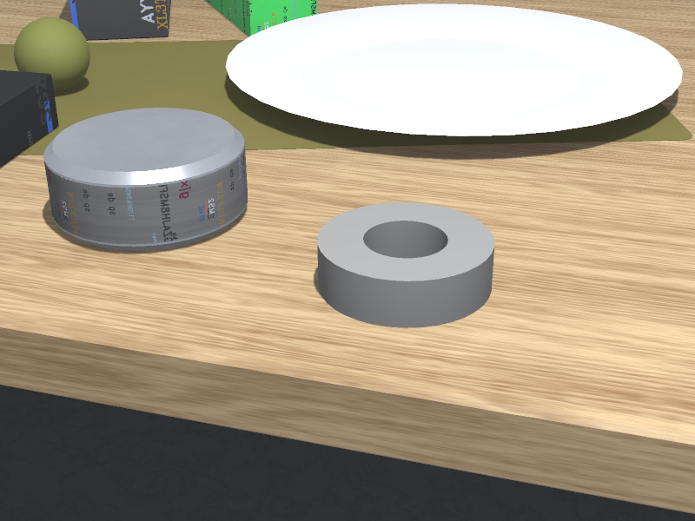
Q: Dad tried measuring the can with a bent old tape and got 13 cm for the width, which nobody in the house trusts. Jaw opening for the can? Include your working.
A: Distance ~ 42.9 cm
Edges: (47, 186), (246, 172)
Size in the image = sqrt((246 - 47)**2 + (186 - 172)**2) = 199 px
Focal length ~ 1020 px
Physical size = distance * size in the image / focal length = 42.9 * 199 / 1020 = 8.4 cm
